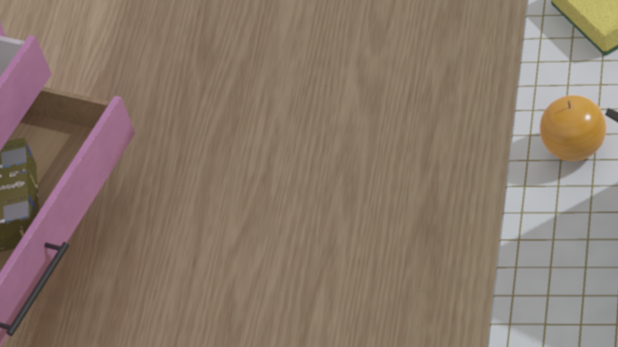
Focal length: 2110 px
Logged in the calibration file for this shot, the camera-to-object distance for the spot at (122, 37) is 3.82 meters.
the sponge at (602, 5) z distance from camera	2.39 meters
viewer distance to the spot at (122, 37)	3.82 meters
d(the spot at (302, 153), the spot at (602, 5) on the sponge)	1.23 meters
